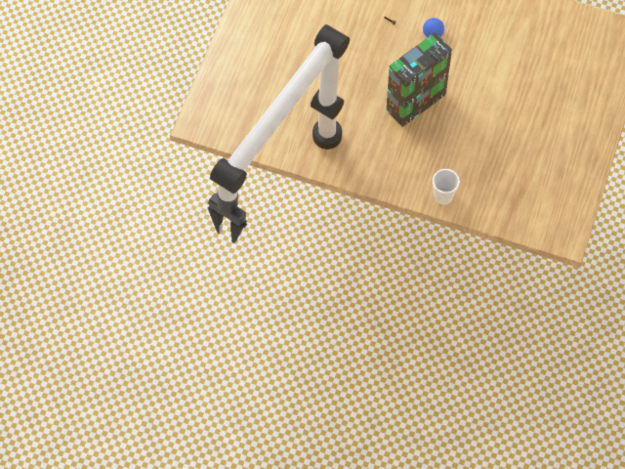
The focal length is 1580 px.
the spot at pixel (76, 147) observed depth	503 cm
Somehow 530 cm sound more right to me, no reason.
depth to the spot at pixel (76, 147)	503 cm
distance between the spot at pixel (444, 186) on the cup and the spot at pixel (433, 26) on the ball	44 cm
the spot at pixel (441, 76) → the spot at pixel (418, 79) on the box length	11 cm
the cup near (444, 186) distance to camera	391 cm
